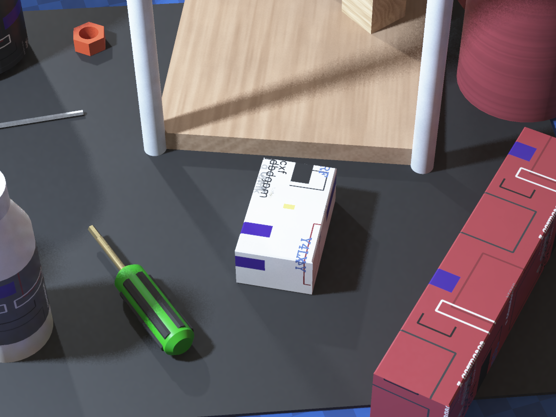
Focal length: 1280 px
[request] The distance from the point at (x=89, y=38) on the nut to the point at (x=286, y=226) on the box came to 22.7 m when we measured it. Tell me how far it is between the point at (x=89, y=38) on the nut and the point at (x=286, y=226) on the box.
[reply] It looks closer to 22.7 centimeters, so I'd double-check that 22.7 m.
